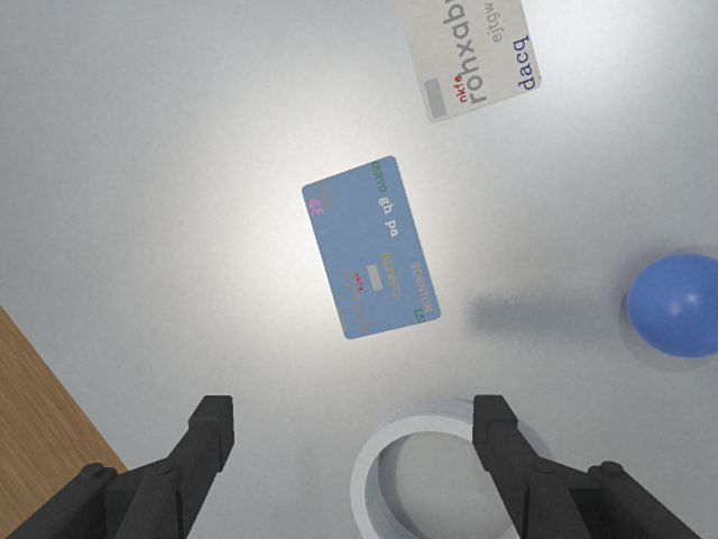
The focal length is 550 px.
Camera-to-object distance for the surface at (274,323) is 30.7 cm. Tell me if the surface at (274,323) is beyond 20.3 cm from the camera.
yes

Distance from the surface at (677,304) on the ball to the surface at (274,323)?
approx. 19.6 cm

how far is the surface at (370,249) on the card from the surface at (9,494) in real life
approx. 145 cm

